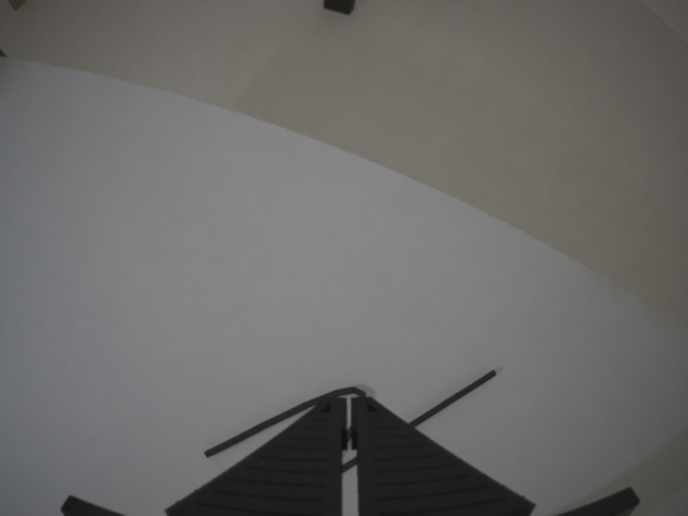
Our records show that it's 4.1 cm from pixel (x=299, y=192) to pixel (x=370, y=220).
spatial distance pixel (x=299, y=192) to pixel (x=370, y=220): 4.1 cm
